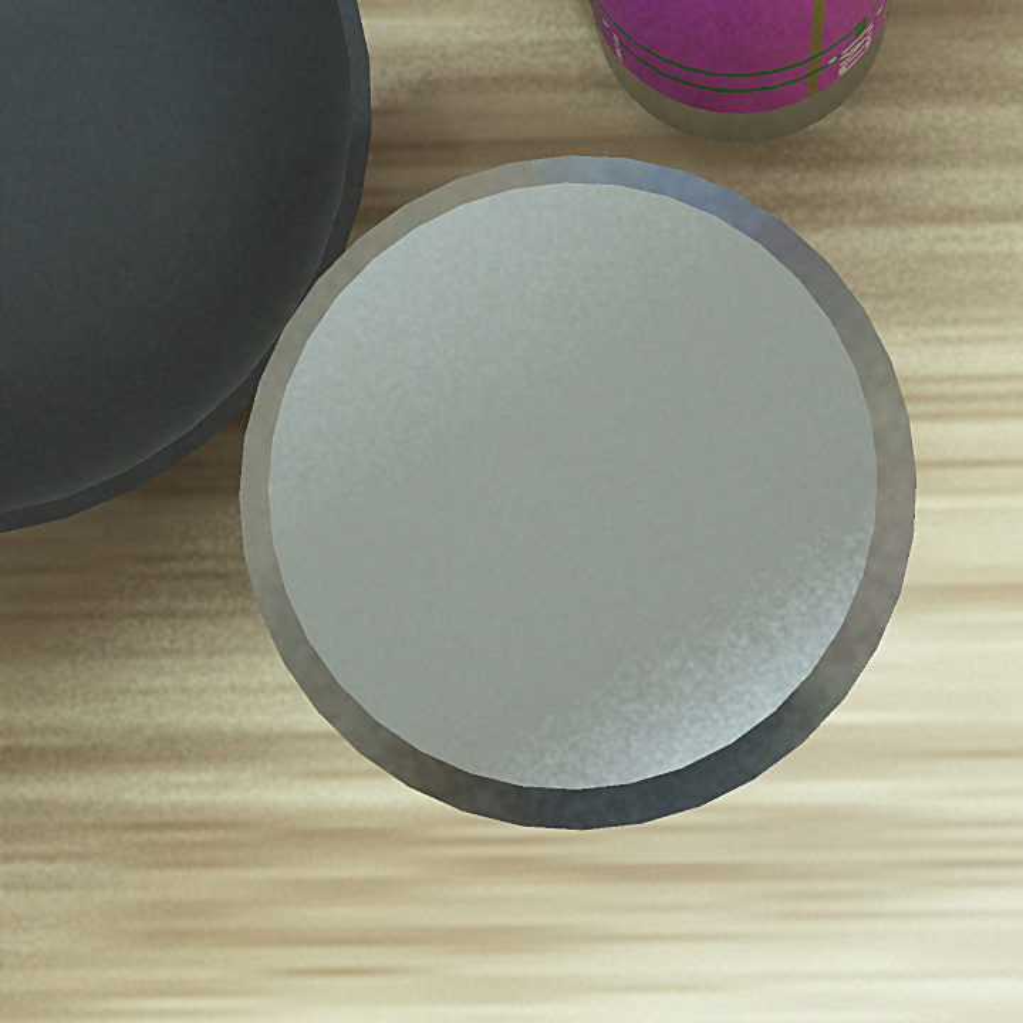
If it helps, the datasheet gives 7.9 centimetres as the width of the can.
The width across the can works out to 7.9 centimetres.
